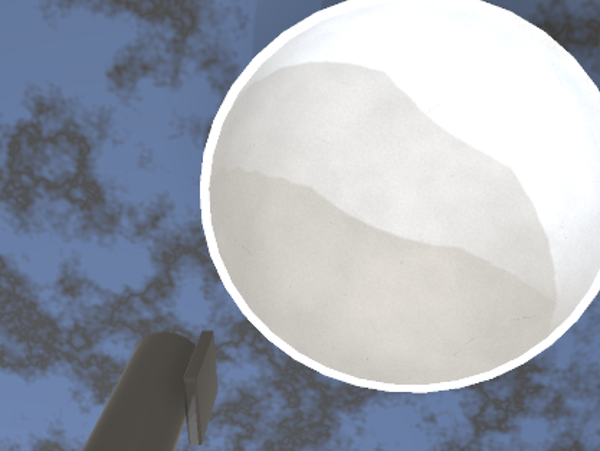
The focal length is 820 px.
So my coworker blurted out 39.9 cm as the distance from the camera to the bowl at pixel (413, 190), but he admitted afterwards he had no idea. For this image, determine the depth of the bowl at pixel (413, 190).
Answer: approx. 30.3 cm
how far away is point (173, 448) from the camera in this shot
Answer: approx. 13.5 cm
